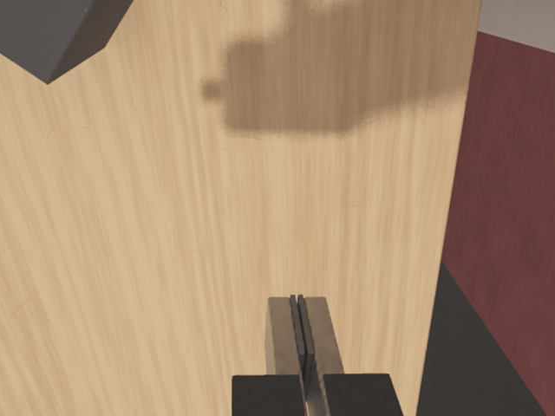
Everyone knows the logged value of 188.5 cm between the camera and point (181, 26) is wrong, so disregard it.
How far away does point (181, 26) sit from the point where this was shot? 28.1 cm
